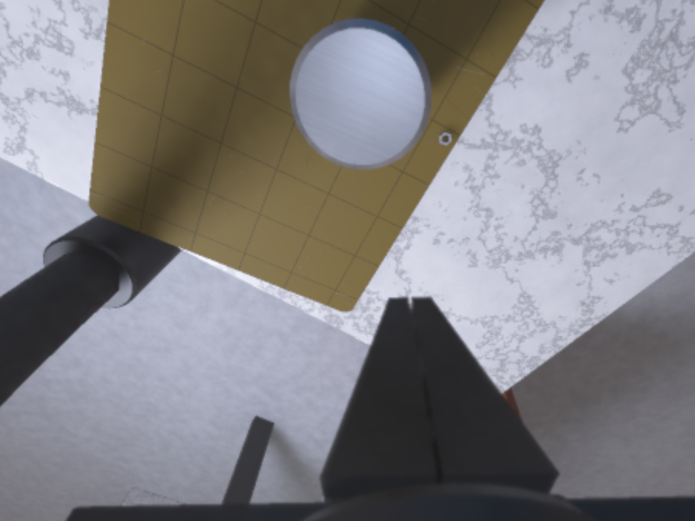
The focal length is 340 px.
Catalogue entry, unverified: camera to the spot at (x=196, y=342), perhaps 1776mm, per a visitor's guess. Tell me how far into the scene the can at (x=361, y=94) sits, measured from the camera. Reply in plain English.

The distance between the lens and the can at (x=361, y=94) is 167mm.

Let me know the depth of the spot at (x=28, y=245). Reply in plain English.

The distance from the camera to the spot at (x=28, y=245) is 1553mm.

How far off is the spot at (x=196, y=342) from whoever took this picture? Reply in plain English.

Along the camera's viewing axis, the spot at (x=196, y=342) is 1780mm out.

